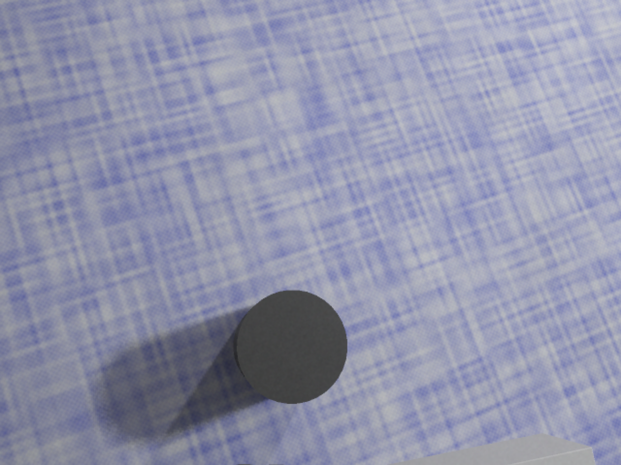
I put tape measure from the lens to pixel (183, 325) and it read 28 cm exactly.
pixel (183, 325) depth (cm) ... 28
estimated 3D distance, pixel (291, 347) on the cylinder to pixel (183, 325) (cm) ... 7.4
